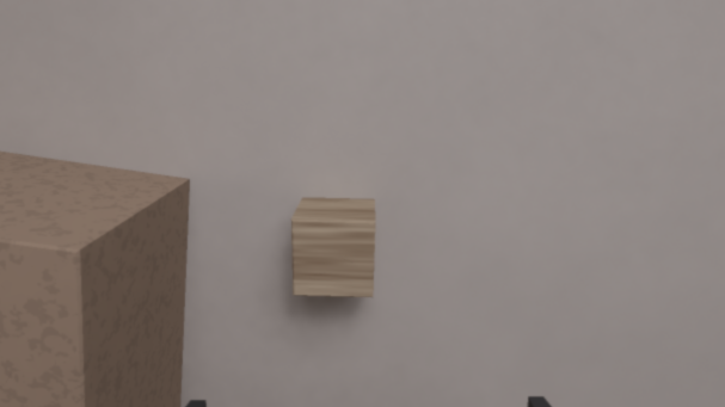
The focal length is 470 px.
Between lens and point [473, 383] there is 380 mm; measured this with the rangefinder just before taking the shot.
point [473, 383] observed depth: 380 mm
